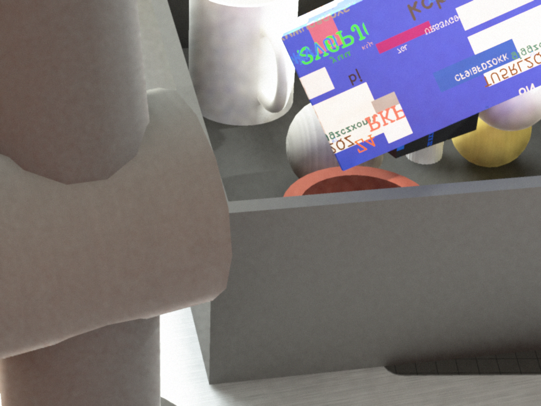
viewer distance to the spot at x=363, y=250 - 83cm
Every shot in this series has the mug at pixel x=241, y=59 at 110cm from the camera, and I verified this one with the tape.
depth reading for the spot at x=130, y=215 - 66cm
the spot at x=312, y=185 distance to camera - 98cm
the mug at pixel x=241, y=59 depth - 110cm
